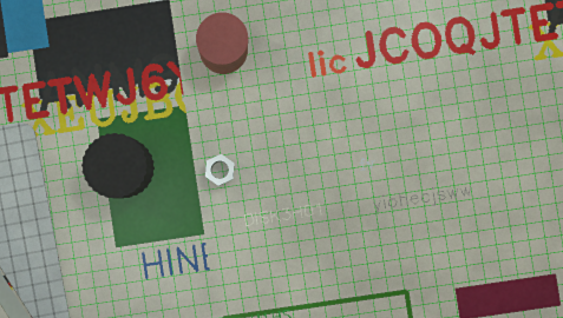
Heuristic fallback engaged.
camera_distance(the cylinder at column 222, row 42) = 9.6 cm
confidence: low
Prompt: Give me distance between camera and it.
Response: 32.6 cm

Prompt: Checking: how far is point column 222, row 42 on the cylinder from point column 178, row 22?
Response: 4.8 cm

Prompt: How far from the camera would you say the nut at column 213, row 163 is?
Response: 33.6 cm

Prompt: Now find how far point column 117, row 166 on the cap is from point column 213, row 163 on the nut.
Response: 6.5 cm

